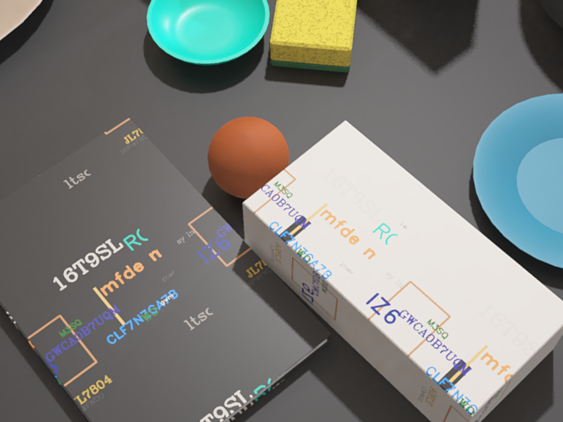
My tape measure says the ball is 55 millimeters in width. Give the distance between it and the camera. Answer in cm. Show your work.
True span = 5.5 cm (given)
Edge pixels: (214, 179), (277, 128)
Span in the image = √((277 − 214)² + (179 − 128)²) = 81 px
Focal length ≈ 990 px
Distance from the camera = focal length × true span / span in the image = 990 × 5.5 / 81 = 67.2 cm
